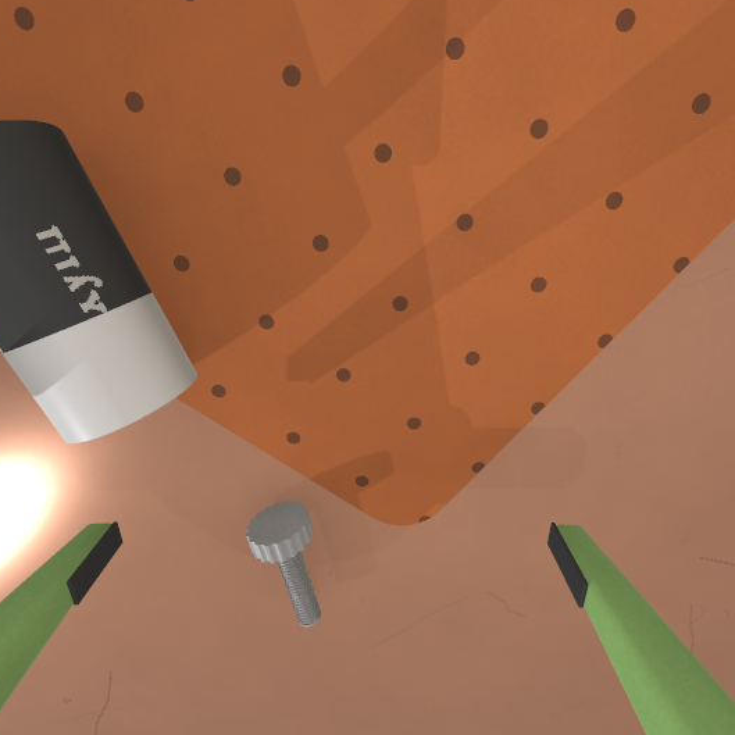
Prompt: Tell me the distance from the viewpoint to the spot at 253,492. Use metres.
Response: Around 0.141 m

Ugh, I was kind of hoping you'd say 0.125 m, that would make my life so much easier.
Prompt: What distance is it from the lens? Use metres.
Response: Around 0.141 m

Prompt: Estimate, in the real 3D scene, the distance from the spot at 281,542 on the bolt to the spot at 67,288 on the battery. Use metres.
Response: Around 0.083 m

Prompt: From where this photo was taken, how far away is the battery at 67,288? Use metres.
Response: Around 0.087 m

